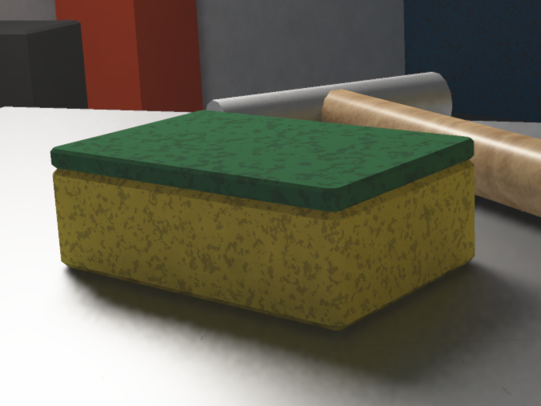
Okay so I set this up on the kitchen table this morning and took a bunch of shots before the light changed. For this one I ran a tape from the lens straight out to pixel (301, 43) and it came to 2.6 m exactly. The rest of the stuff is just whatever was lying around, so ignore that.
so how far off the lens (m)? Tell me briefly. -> Using the given value, 2.6 m.
